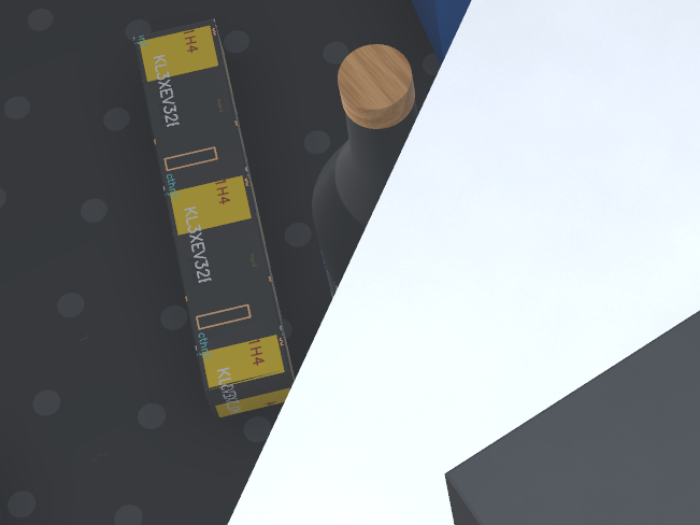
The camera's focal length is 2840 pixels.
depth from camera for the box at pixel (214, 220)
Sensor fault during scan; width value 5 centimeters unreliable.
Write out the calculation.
Actual size ≈ 4.3 cm
Edge pixels: (172, 227), (257, 209)
Apparent size = √((257 - 172)² + (227 - 209)²) = 87 px
Depth = focal length × actual size / apparent size = 2840 × 4.3 / 87 = 140.4 cm
